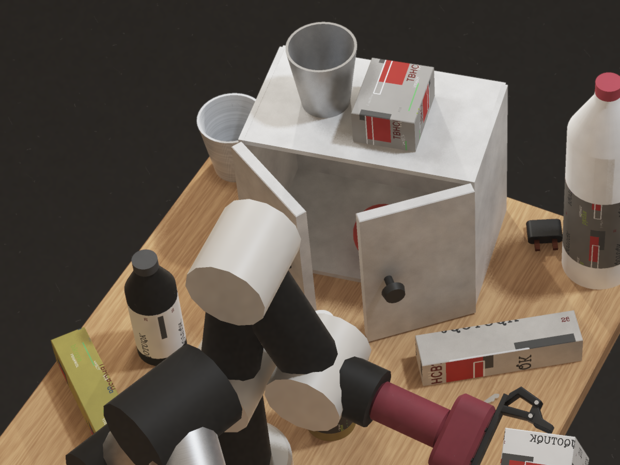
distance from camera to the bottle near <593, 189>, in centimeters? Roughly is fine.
roughly 229 cm
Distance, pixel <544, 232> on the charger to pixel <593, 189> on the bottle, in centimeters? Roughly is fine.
roughly 19 cm
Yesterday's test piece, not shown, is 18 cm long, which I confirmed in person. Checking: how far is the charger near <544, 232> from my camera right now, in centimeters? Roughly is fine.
roughly 247 cm
